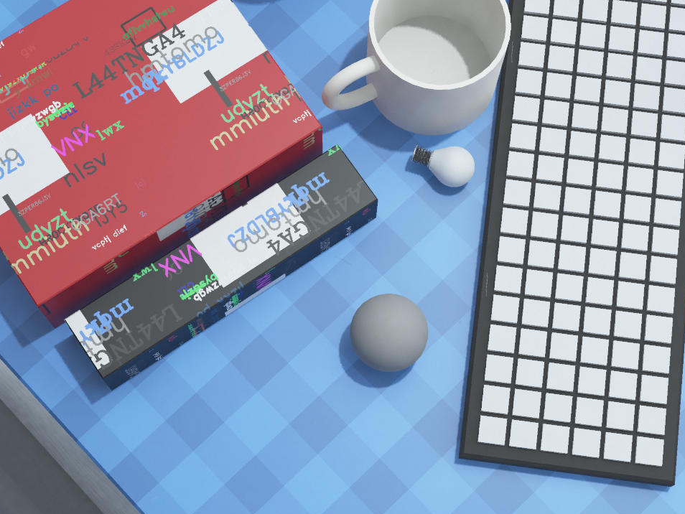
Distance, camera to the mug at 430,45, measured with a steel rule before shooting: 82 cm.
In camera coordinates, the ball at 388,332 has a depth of 74 cm.
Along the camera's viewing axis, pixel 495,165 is 79 cm out.
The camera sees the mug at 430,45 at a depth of 82 cm.
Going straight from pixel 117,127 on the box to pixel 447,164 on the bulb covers 18 cm.
